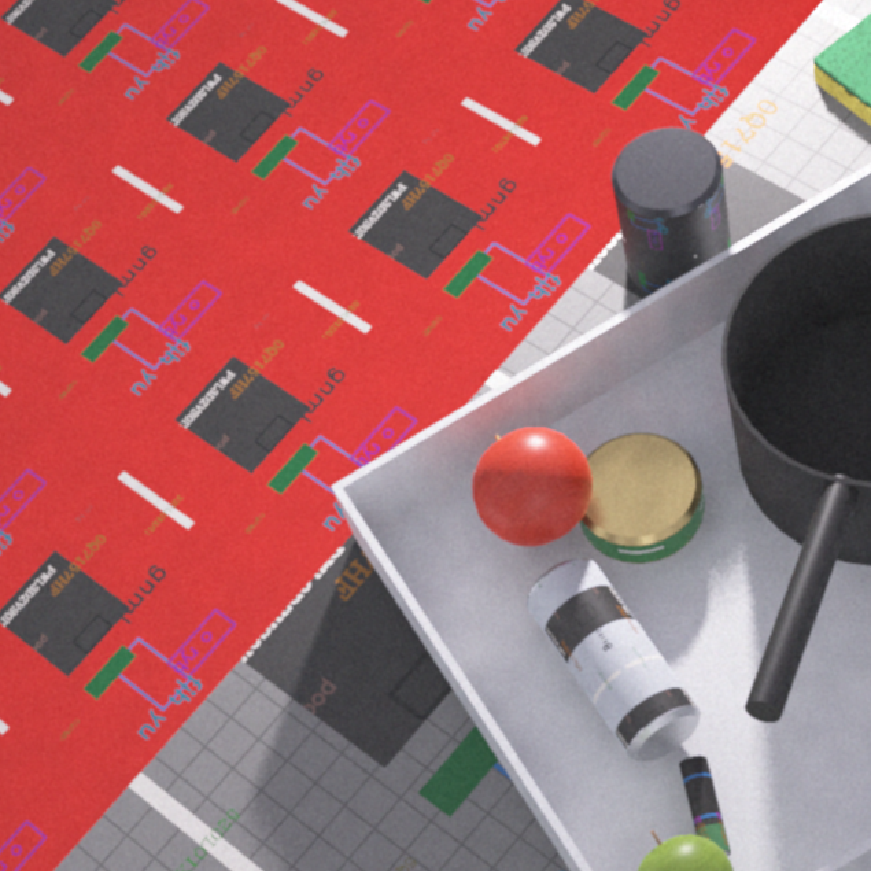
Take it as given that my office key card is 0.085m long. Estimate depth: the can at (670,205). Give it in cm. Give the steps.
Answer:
Physical span ≈ 7.0 cm
Edges: (619, 218), (724, 199)
Span in pixels = √((724 − 619)² + (218 − 199)²) = 107 px
Focal length ≈ 2250 px
Depth = focal length × physical span ÷ span in pixels = 2250 × 7.0 ÷ 107 = 147.2 cm
